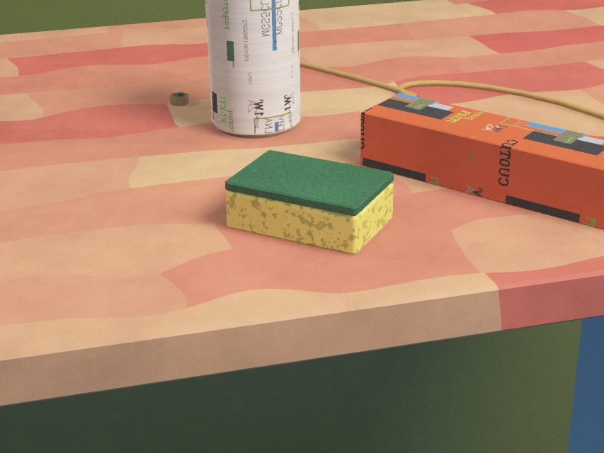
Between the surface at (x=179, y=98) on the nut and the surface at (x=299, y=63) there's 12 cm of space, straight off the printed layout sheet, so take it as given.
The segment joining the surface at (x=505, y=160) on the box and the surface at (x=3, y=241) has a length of 32.6 cm.
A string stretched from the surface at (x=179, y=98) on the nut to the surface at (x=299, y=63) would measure 12 cm.
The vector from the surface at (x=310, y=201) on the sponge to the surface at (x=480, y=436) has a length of 115.5 cm.
